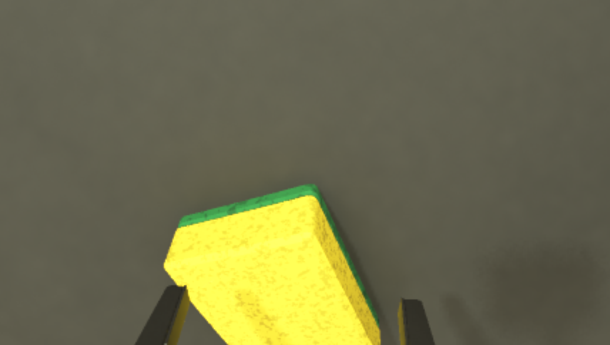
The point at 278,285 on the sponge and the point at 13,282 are 17 centimetres apart.
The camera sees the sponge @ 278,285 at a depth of 16.8 centimetres.
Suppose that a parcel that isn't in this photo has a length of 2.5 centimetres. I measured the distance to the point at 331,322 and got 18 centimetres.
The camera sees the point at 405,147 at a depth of 16.4 centimetres.
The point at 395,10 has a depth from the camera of 13.5 centimetres.
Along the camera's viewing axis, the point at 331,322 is 18 centimetres out.
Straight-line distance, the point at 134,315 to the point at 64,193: 8.4 centimetres.
